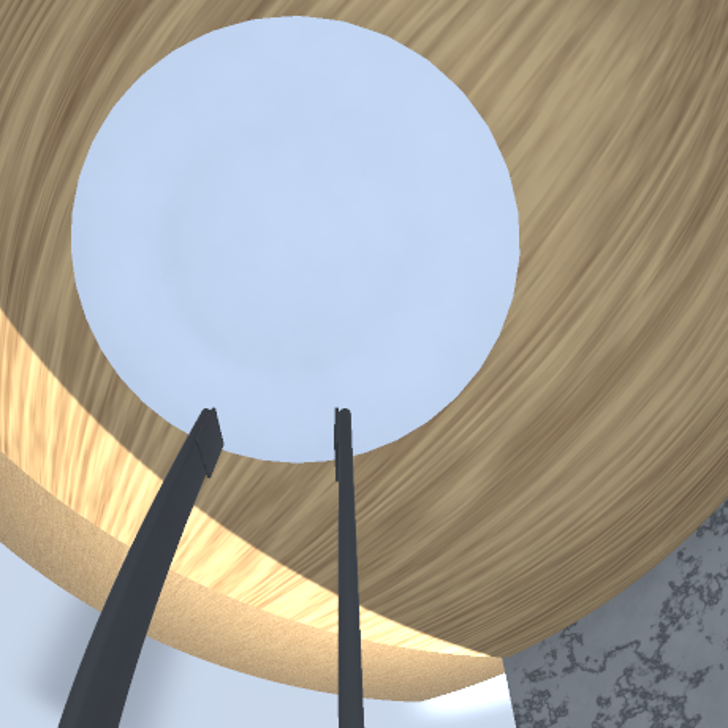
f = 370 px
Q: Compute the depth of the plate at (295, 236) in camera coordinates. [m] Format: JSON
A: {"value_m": 0.17}
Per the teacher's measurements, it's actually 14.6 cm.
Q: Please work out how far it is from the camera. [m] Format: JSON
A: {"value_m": 0.146}
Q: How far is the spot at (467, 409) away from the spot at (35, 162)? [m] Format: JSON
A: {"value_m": 0.279}
